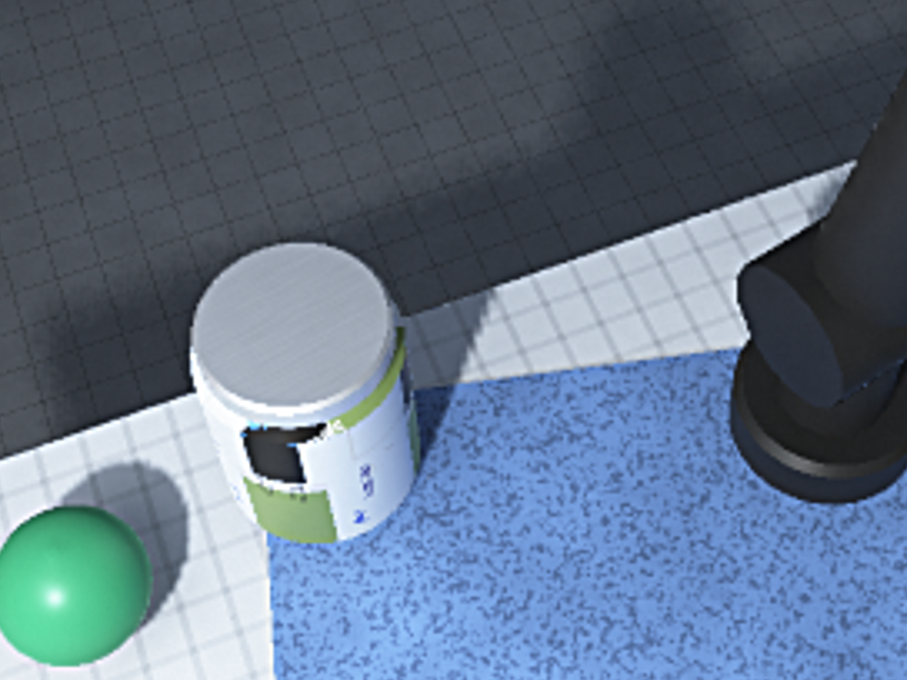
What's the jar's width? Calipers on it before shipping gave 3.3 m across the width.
That 3.3 m doesn't fit this picture. I'd estimate 3.3 inches.
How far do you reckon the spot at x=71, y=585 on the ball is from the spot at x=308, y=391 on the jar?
5 inches.
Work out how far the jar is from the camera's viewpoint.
26.6 inches.
